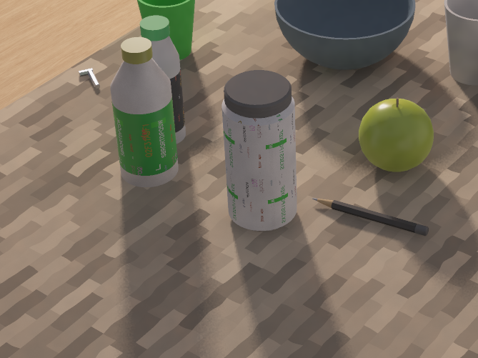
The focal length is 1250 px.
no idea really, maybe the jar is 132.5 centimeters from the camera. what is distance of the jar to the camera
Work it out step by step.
Actual span ≈ 6.7 cm
Opposite edges: (224, 151), (295, 149)
Span in the image = sqrt((295 - 224)^2 + (151 - 149)^2) = 71 px
Distance = focal length * actual span / span in the image = 1250 * 6.7 / 71 = 118.0 cm
